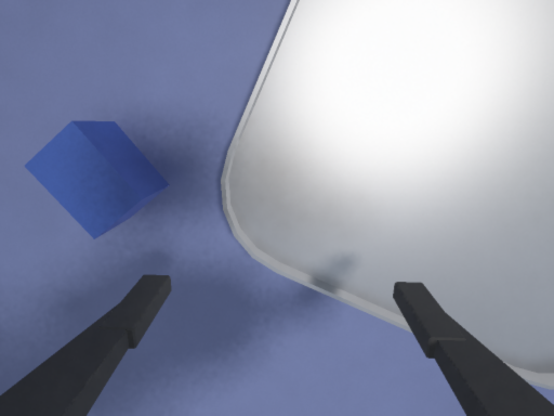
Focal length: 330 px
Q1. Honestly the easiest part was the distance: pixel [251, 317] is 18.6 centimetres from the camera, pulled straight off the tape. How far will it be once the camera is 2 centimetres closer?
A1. 16.6 centimetres

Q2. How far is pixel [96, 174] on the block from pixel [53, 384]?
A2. 8.3 centimetres

